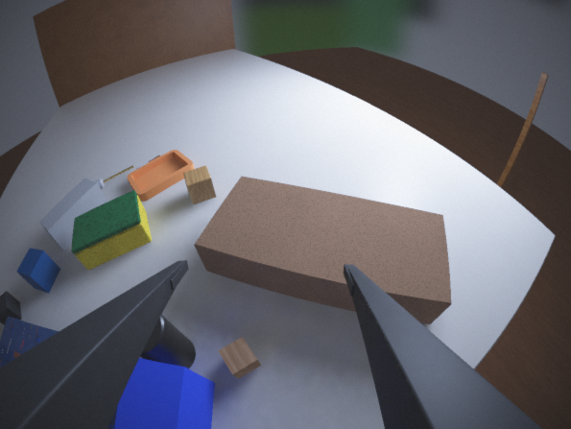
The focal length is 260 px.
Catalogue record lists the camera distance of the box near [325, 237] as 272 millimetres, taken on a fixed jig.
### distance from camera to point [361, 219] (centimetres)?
28.8

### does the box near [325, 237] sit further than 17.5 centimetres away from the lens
Yep

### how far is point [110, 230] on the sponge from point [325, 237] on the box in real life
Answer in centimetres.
27.8

